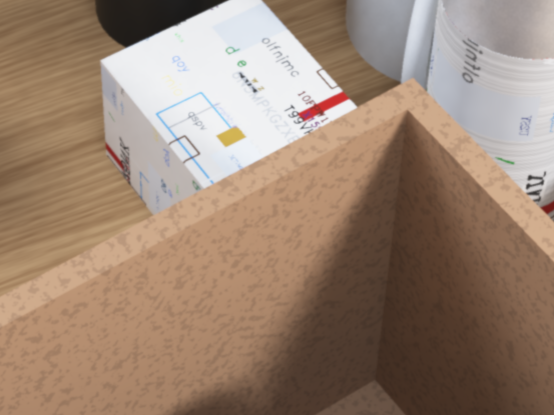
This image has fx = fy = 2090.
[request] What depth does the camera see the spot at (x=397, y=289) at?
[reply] 780 millimetres
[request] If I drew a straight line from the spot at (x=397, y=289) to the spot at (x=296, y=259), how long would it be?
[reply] 63 millimetres
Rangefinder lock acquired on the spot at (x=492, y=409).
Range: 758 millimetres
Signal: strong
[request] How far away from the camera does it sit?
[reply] 758 millimetres
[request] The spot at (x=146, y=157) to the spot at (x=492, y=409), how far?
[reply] 193 millimetres
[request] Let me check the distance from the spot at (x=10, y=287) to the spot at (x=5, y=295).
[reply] 212 millimetres
